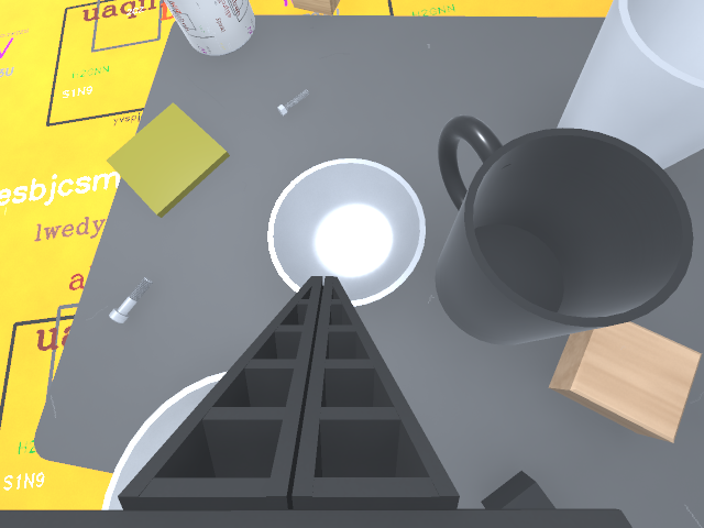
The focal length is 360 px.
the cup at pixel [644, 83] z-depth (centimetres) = 13.9
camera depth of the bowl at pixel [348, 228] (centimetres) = 22
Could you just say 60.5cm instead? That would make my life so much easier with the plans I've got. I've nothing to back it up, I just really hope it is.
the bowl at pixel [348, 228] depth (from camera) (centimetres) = 22
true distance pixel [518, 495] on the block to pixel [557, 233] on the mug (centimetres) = 12.6
